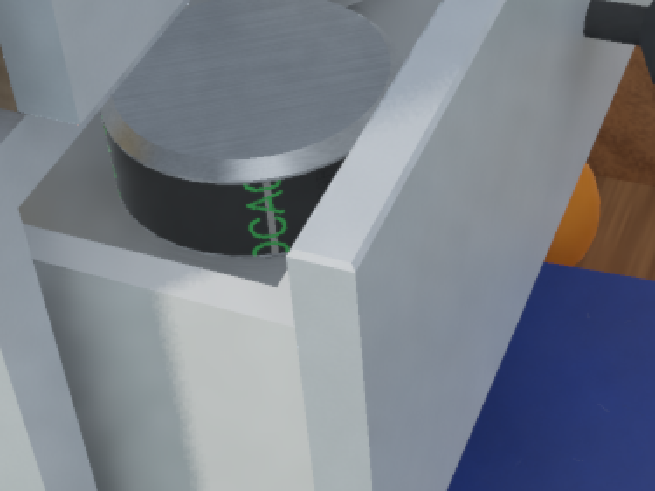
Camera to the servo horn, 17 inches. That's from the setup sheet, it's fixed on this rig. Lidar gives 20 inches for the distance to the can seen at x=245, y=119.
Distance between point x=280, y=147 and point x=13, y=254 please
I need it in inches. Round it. 7 inches
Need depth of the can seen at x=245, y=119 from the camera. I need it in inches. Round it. 20 inches
